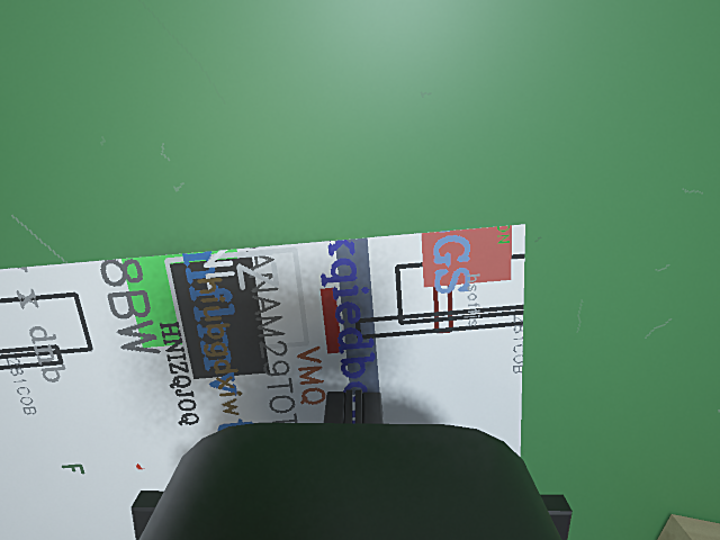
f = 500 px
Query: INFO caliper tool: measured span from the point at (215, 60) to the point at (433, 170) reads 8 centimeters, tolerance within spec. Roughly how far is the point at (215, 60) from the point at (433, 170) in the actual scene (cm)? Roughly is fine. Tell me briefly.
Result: I'll go with the given 8 centimeters.
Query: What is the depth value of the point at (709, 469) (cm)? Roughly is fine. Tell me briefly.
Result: 21 centimeters from the camera.
